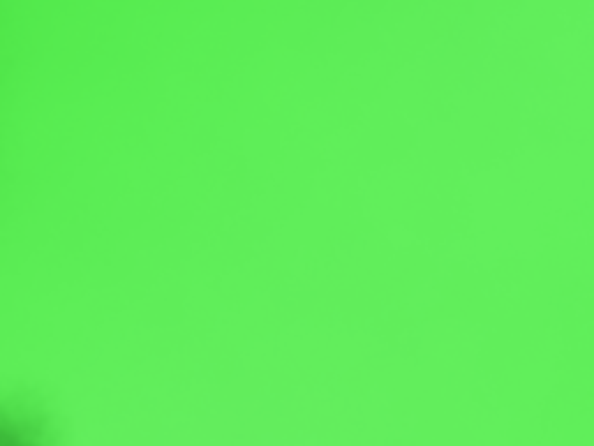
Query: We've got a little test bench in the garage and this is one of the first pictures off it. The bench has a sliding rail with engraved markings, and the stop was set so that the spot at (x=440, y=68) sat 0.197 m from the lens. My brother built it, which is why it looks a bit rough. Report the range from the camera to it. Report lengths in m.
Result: 0.197 m.
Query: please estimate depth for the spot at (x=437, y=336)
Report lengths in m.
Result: 0.187 m.
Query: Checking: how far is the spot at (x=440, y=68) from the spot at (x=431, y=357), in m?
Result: 0.048 m.
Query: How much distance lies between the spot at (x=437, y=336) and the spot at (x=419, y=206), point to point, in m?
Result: 0.021 m.
